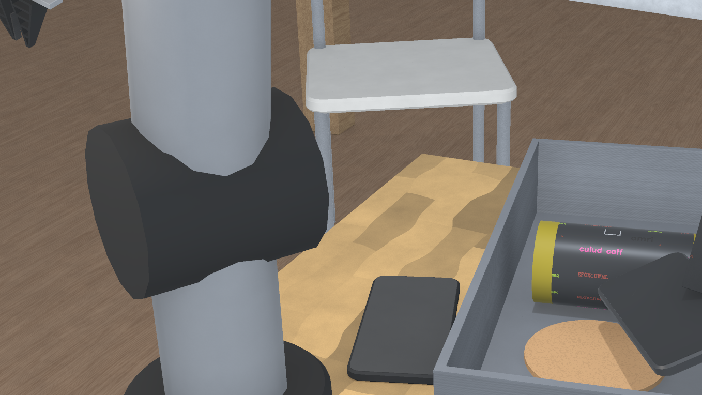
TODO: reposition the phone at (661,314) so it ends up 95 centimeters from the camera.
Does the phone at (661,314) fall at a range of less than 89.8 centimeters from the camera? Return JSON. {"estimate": true}
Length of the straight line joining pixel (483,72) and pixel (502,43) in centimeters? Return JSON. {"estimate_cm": 190.9}
